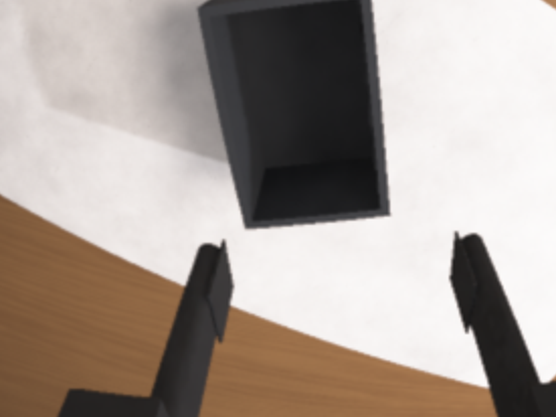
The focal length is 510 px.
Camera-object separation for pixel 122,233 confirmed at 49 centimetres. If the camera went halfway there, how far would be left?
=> 24.5 centimetres
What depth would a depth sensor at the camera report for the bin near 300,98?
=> approx. 39.2 centimetres
